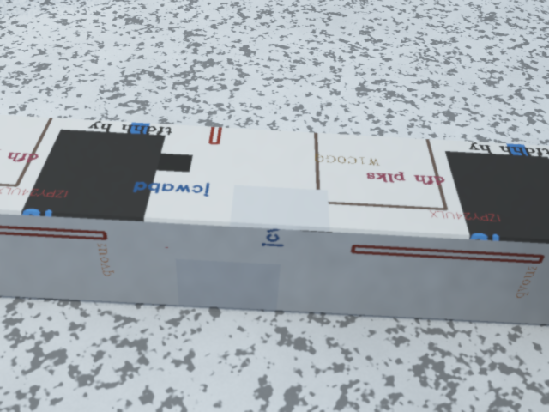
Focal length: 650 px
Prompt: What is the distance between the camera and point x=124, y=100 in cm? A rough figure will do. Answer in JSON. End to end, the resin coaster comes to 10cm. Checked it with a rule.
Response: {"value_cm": 27}

